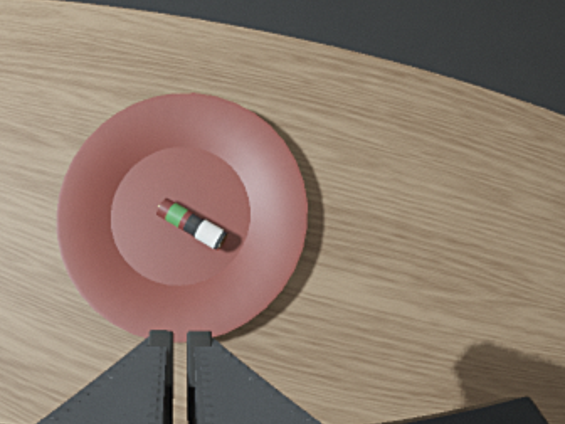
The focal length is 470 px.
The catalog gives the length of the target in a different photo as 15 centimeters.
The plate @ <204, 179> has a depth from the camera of 33 centimeters.
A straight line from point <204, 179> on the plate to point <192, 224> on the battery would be 4 centimeters long.
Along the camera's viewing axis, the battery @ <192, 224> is 31 centimeters out.
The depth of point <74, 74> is 35 centimeters.
